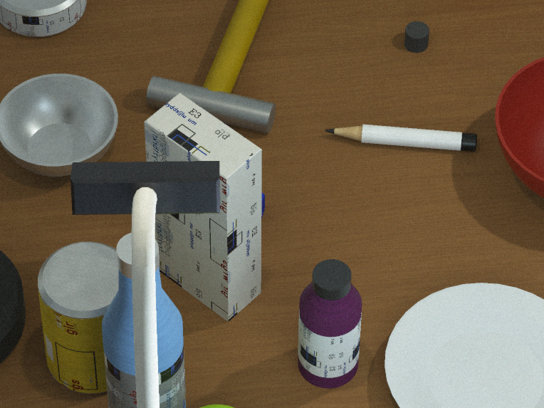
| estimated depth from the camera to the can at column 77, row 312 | 178 centimetres |
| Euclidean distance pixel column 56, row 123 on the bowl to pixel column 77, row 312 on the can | 30 centimetres |
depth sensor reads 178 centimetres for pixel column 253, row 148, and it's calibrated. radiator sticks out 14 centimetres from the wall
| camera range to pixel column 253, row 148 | 178 centimetres |
